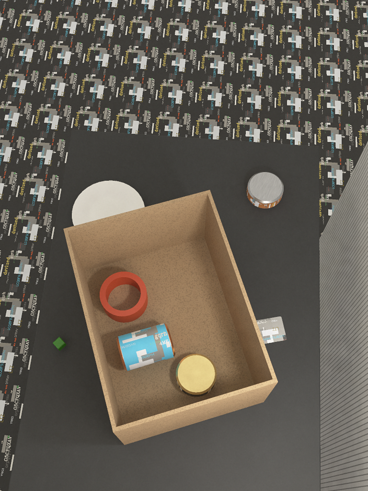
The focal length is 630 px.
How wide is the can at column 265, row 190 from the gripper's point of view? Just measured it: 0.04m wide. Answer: 0.04m, going by the figure you gave.
